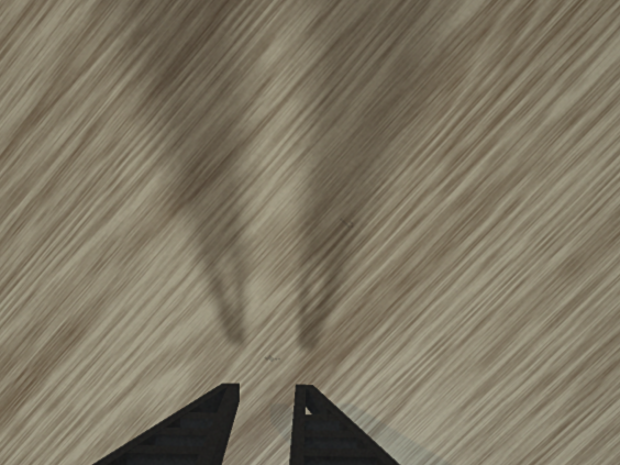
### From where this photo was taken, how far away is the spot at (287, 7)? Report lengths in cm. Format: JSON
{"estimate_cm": 12}

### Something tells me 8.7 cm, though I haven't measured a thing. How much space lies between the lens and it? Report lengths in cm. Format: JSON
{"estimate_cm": 12}

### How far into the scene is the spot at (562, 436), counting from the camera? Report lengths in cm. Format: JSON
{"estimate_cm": 13.1}

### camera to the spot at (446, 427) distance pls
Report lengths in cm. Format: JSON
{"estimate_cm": 13.2}

